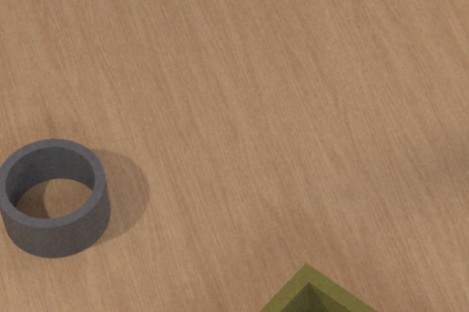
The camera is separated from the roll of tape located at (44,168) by 4.2 ft.
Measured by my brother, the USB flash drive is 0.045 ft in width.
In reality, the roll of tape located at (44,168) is 0.3 ft wide.
